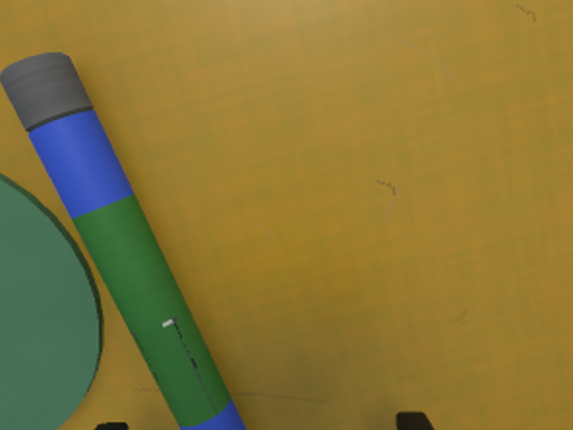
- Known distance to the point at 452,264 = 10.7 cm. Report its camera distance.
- 10.7 cm
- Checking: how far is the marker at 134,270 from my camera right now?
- roughly 9.6 cm
